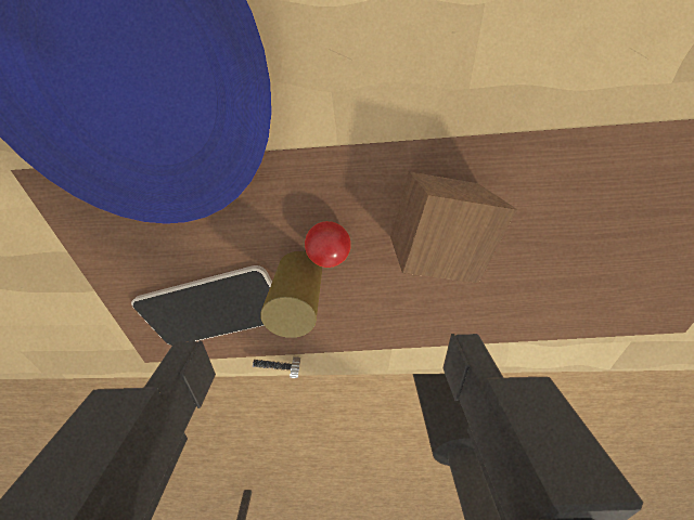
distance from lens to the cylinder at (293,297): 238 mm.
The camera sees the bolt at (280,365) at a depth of 384 mm.
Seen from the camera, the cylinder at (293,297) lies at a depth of 238 mm.
